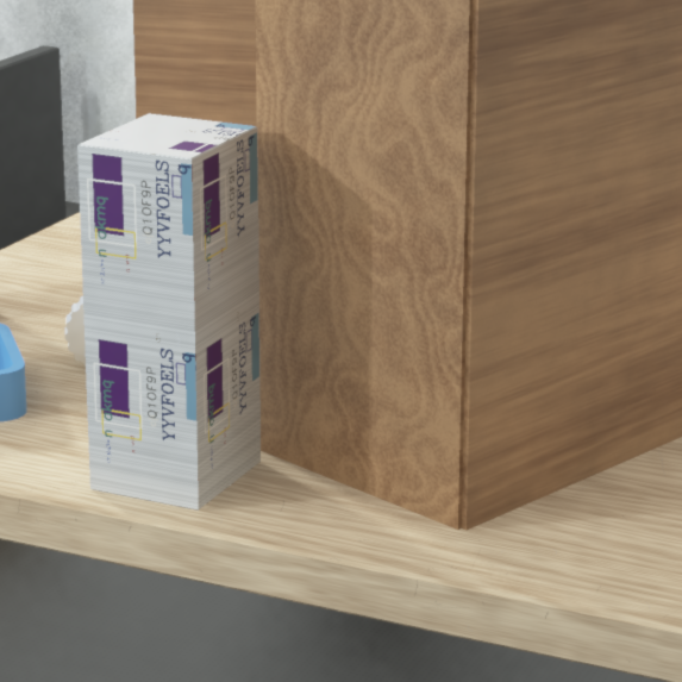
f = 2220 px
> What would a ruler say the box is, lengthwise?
~208 millimeters
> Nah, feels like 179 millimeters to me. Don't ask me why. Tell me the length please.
~208 millimeters
